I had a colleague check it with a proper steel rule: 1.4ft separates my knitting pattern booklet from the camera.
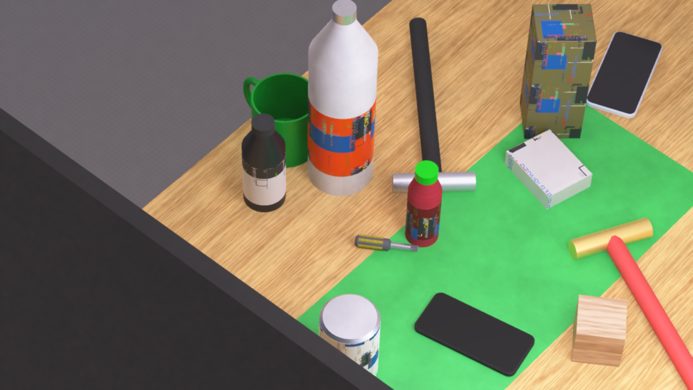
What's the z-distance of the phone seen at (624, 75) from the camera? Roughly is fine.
Roughly 9ft
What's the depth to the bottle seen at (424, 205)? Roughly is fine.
Roughly 8ft
